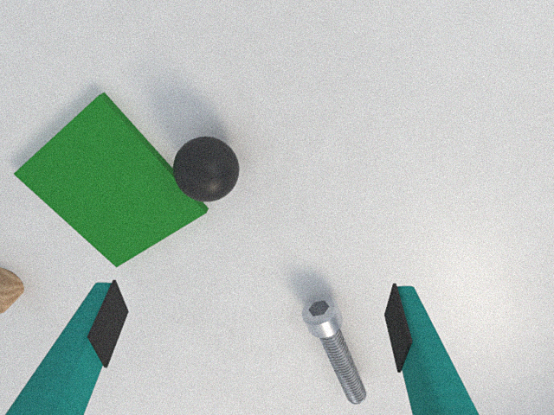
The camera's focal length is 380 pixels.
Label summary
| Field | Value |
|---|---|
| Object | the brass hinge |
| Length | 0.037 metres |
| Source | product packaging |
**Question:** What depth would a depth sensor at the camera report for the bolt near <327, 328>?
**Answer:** 0.304 metres

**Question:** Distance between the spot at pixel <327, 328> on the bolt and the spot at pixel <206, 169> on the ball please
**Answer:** 0.161 metres

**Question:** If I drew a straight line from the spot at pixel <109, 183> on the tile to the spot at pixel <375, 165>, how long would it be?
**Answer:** 0.193 metres

